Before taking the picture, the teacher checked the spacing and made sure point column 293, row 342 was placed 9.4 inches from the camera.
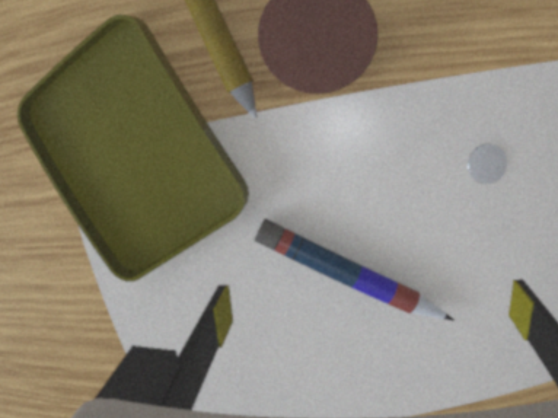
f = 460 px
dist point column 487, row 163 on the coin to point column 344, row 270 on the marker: 3.3 inches.
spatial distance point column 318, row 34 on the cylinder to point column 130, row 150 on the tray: 4.3 inches.
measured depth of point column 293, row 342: 9.4 inches.
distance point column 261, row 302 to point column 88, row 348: 4.7 inches.
